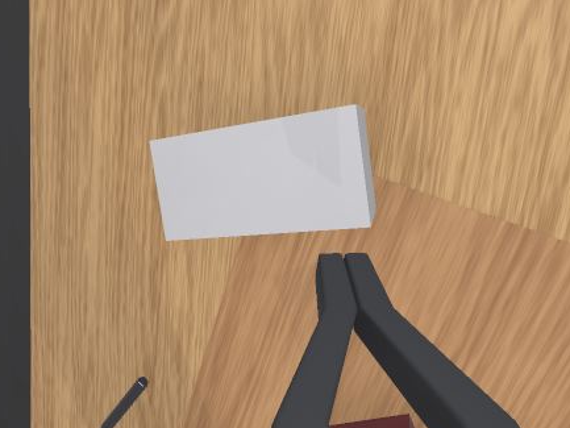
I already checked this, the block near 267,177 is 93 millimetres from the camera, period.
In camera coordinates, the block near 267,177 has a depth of 93 millimetres.
